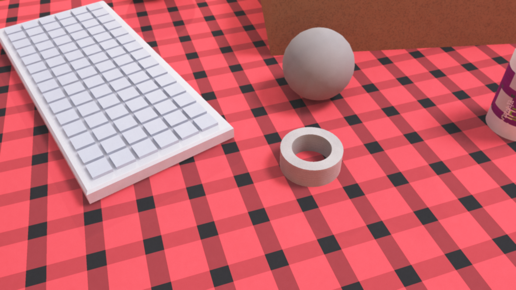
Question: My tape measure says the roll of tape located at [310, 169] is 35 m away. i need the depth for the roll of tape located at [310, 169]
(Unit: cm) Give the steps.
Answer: 35 m can't be right, so I'll go by the picture.
True size ≈ 4.8 cm
Opposite edges: (280, 154), (341, 159)
Size in the image = √((341 - 280)² + (159 - 154)²) = 61 px
Focal length ≈ 450 px
Distance = focal length · true size / size in the image = 450 · 4.8 / 61 = 35.4 cm
